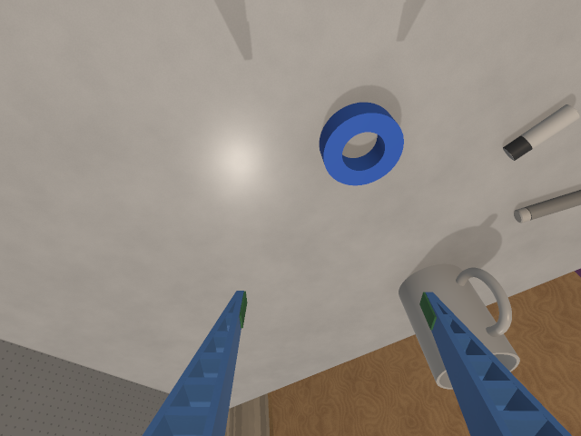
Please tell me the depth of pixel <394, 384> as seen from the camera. I'd estimate 60.7cm.
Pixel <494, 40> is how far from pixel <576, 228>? It's about 25.9cm.
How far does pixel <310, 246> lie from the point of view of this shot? Pixel <310, 246> sits about 32.3cm away.
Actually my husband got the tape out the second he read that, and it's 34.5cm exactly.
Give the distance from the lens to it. 34.5cm, as you mentioned.
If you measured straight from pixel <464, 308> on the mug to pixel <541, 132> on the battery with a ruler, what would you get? I get 18.7cm.
